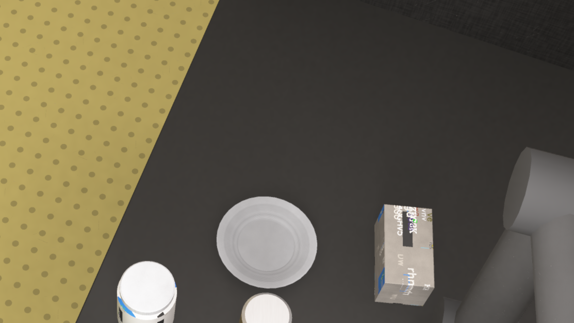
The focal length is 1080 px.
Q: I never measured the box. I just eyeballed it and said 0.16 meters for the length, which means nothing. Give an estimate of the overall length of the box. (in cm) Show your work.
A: Depth ≈ 155.6 cm
Endpoints: (404, 206), (404, 304)
Span in the image = 304 − 206 = 98 px
Real span = depth × span in the image / focal length = 155.6 × 98 / 1080 = 14.1 cm
